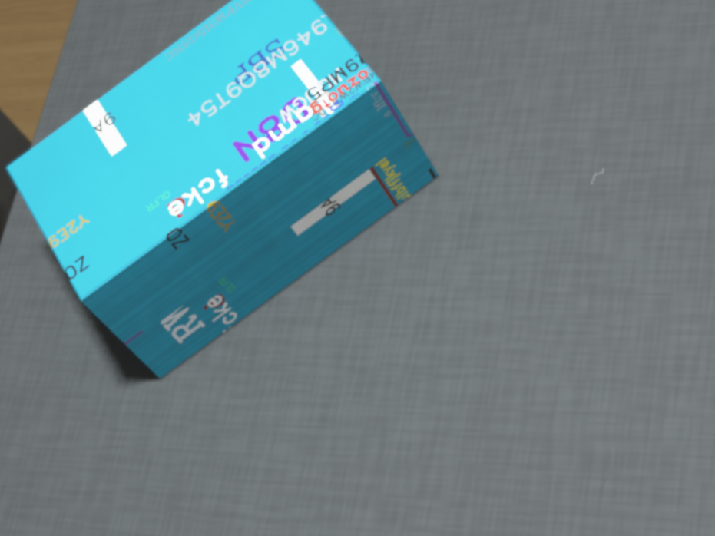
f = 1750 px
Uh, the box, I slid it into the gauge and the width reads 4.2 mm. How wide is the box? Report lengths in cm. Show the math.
4.2 mm can't be right, so I'll go by the picture.
Distance ≈ 63.4 cm
Opposite edges: (70, 281), (367, 64)
Span in the image = sqrt((367 - 70)^2 + (281 - 64)^2) = 368 px
Physical span = distance * span in the image / focal length = 63.4 * 368 / 1750 = 13.3 cm
